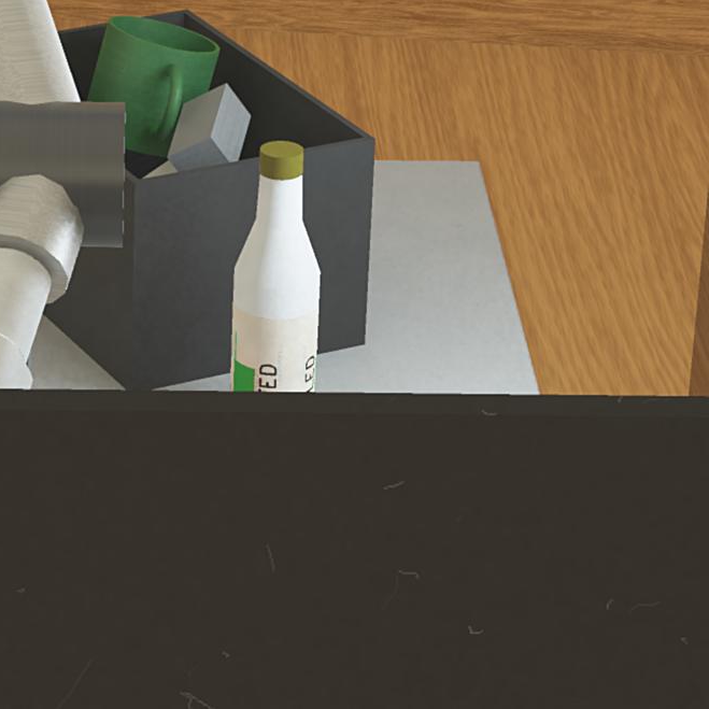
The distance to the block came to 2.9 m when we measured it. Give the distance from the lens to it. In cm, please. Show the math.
Distance = 290.0 cm (as stated)
So the depth is 290.0 cm.
